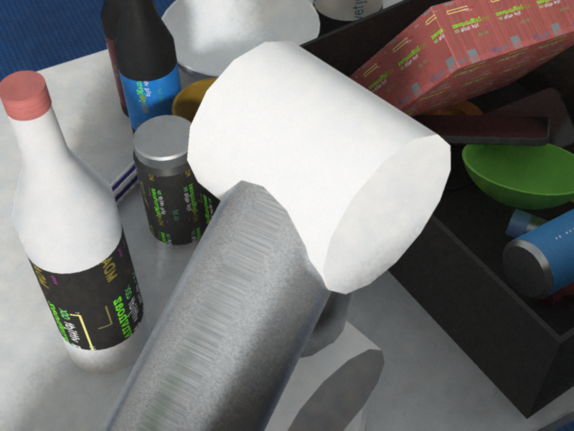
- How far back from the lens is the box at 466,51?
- 69.7 centimetres
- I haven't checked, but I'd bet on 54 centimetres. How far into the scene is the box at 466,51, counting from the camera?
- 69.7 centimetres
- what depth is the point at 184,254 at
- 81.3 centimetres
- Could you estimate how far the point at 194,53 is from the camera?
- 100.4 centimetres
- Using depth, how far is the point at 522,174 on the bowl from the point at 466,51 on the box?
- 15.5 centimetres
